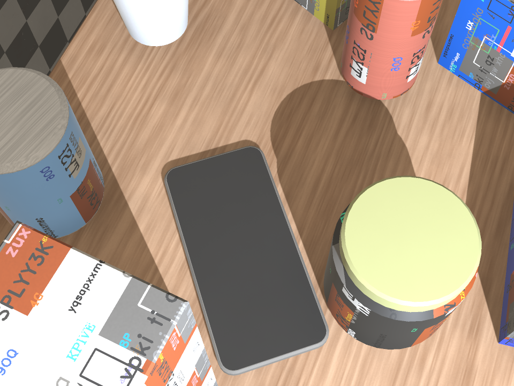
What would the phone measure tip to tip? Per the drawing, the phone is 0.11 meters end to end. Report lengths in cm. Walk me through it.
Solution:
Actual span = 11.0 cm (as stated)
Answer: 11.0 cm
